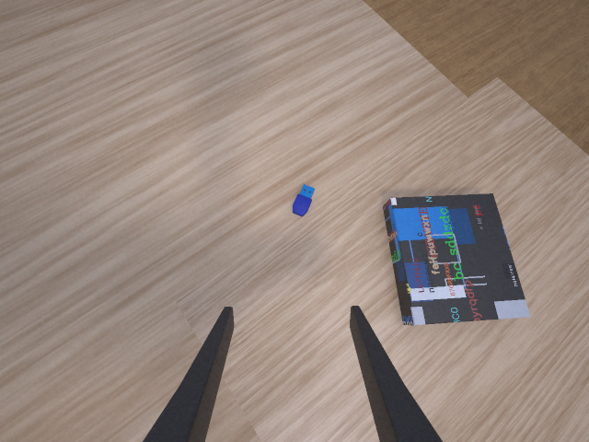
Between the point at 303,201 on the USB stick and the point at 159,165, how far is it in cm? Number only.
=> 14.7
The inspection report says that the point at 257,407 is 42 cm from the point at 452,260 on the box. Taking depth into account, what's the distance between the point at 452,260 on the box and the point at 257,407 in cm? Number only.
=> 42
